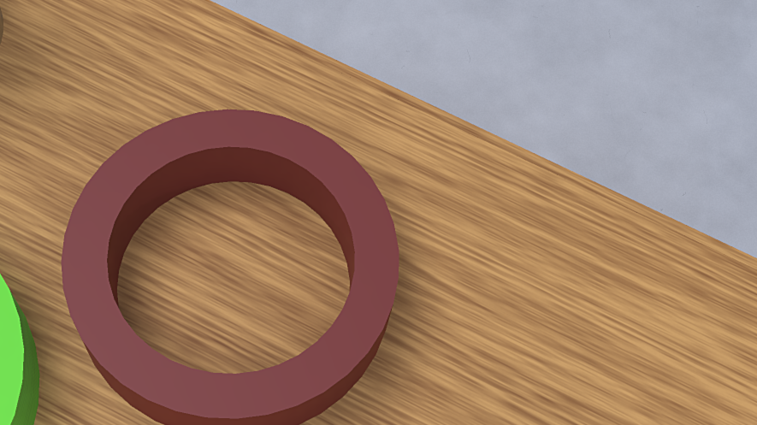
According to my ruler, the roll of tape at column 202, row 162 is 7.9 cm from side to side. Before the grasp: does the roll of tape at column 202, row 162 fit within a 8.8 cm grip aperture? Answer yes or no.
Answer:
yes
